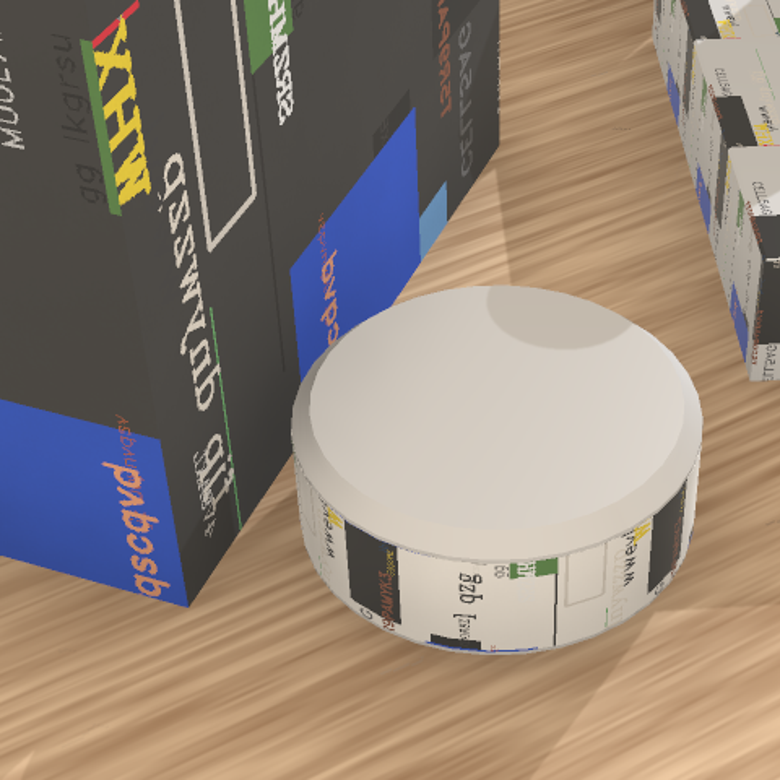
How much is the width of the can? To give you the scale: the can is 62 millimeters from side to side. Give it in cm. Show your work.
Physical size = 6.2 cm (from the question)
So the width is 6.2 cm.
